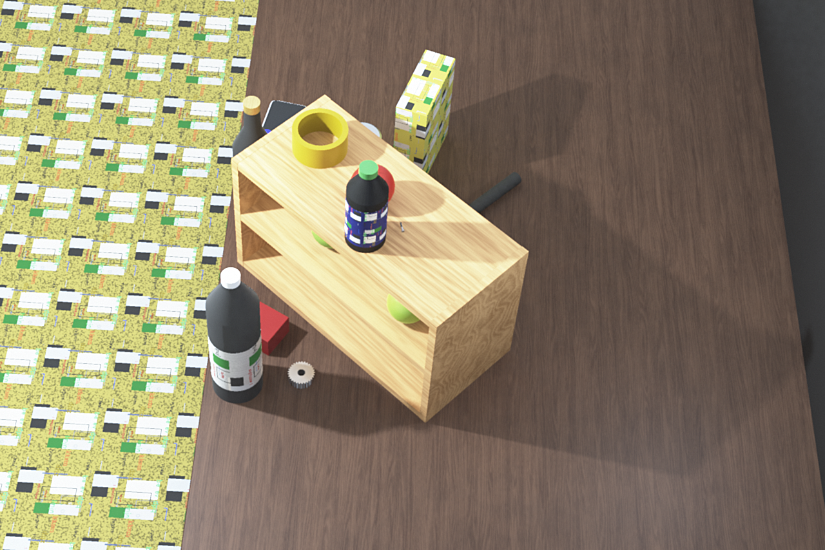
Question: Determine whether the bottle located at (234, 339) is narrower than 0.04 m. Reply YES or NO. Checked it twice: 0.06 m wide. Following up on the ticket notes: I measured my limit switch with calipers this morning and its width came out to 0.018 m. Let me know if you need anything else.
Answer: NO.

